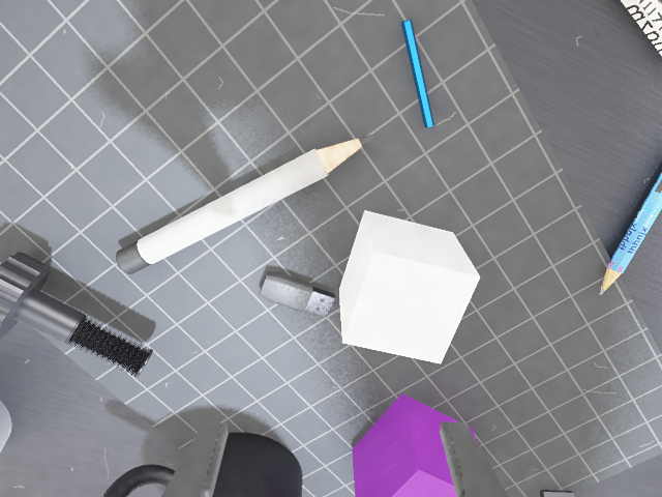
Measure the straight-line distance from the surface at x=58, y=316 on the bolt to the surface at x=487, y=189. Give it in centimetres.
Around 20.3 cm.
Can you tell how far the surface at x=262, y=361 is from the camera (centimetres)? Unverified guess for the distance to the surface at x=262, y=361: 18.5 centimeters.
Around 26.3 cm.
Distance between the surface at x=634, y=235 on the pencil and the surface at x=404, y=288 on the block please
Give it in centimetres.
Around 11.9 cm.
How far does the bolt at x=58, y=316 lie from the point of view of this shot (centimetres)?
Around 22.1 cm.
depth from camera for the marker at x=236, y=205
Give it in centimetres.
Around 21.1 cm.
